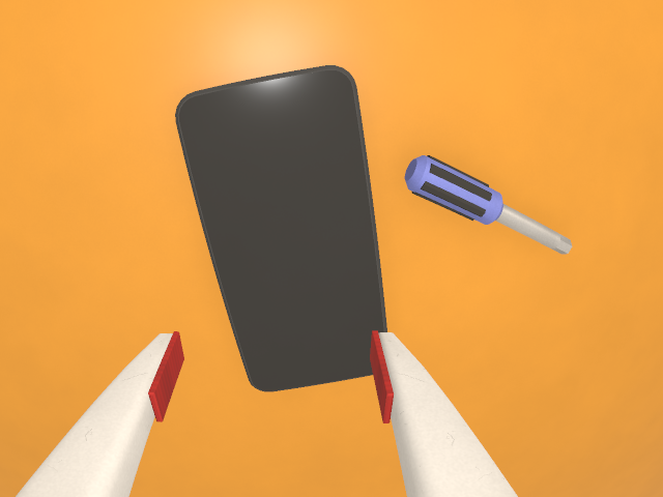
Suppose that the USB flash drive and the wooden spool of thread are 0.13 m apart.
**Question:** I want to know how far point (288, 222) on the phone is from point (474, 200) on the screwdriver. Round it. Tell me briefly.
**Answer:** Estimated: 0.08 m.

